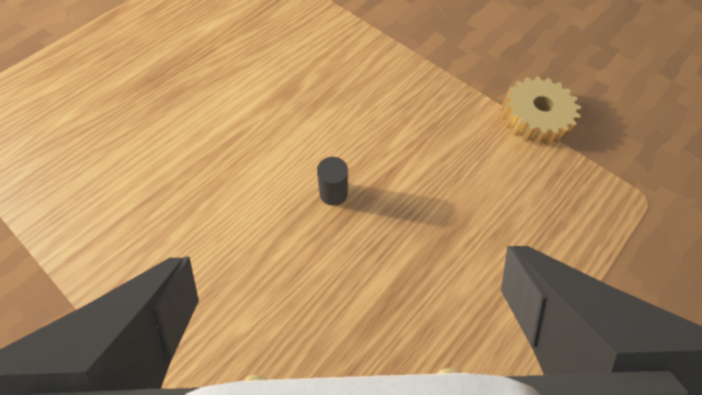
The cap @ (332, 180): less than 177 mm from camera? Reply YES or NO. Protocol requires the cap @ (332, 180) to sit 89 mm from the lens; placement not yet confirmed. NO
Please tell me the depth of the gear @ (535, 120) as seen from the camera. 270 mm
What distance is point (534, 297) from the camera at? 114 mm
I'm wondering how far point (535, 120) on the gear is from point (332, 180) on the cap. 136 mm
